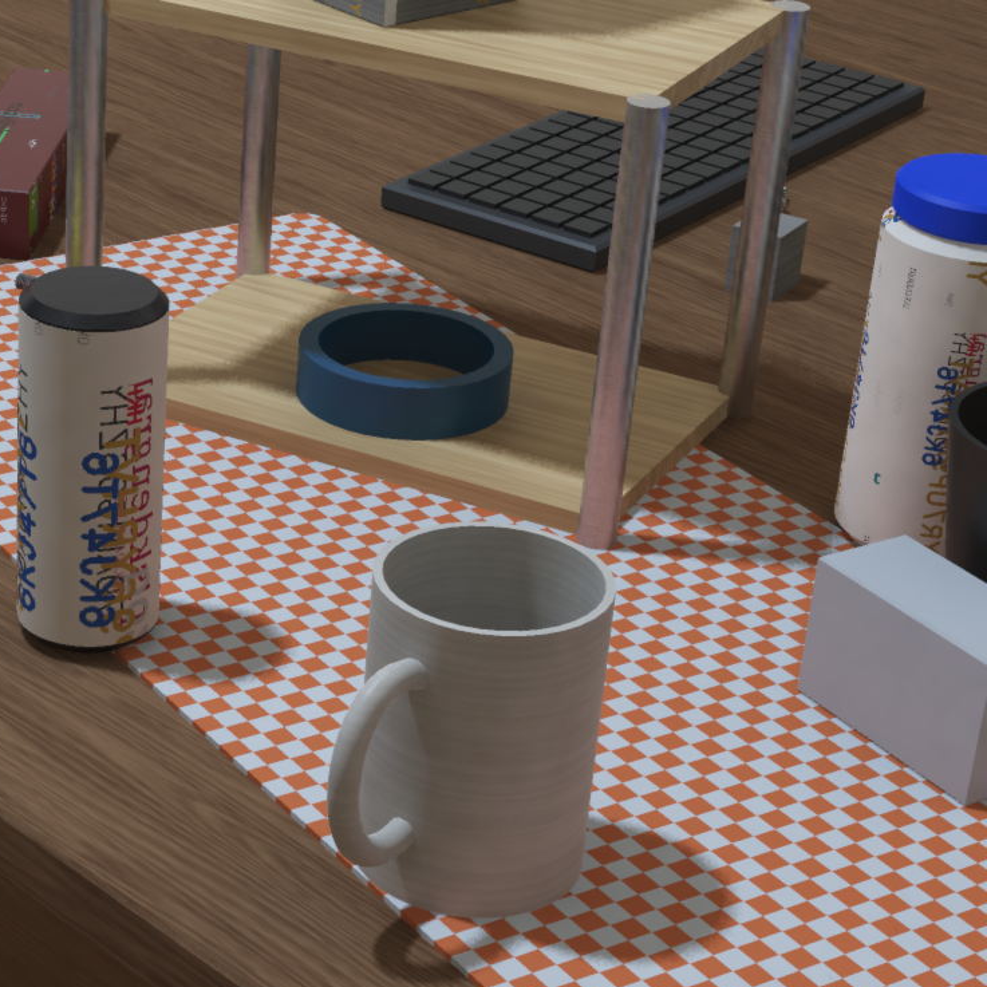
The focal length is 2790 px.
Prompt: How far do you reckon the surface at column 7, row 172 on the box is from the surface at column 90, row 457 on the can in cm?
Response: About 42.8 cm.

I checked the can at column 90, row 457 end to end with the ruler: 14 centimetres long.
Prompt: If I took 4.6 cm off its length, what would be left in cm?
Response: 9.4 cm.

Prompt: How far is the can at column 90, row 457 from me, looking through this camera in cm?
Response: About 97.9 cm.

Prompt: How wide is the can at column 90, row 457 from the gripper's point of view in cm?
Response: About 5.2 cm.

